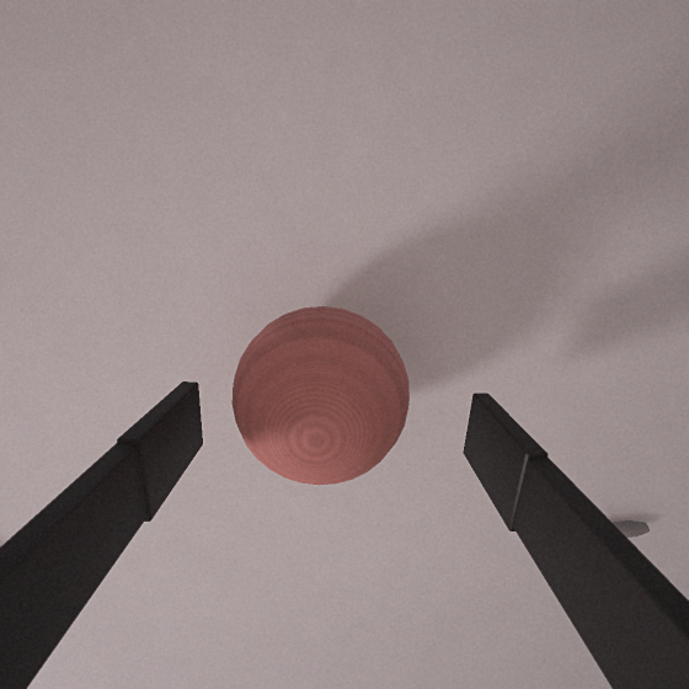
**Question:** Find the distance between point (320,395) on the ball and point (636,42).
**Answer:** 17.4 centimeters

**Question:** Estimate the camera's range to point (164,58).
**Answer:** 12.8 centimeters

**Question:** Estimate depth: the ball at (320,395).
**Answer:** 9.9 centimeters

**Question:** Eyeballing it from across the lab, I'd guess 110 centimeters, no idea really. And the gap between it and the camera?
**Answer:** 9.9 centimeters

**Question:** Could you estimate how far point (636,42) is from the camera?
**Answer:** 12.6 centimeters

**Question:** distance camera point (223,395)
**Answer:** 16.9 centimeters

